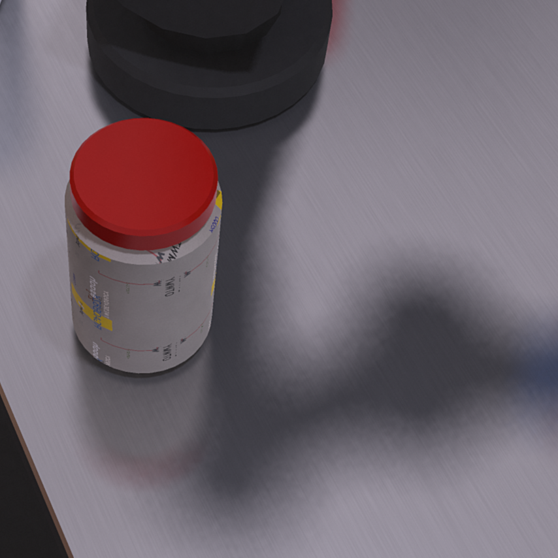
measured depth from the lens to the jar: 61.1 cm
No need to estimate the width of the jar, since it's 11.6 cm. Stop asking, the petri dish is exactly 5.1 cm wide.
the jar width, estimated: 11.6 cm
